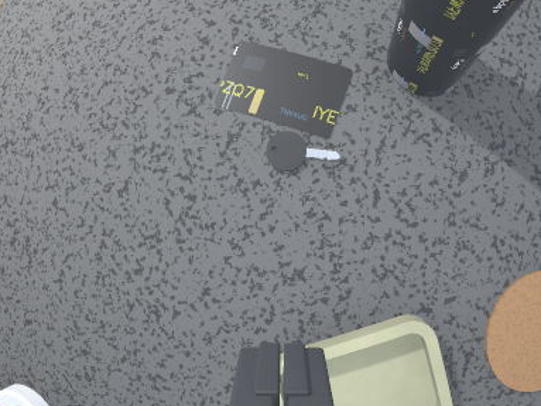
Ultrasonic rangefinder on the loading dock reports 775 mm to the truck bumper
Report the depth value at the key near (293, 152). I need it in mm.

251

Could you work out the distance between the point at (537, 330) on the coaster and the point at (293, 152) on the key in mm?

216

